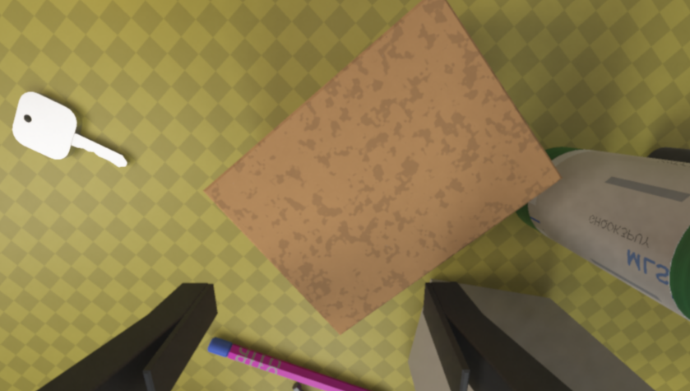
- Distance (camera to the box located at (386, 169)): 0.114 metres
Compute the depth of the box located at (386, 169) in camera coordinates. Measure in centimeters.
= 11.4
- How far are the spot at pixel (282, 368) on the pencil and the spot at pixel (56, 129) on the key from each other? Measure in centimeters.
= 20.6
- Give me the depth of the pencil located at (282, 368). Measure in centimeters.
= 22.1
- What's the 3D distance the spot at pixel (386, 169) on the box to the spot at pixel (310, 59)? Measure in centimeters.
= 10.1
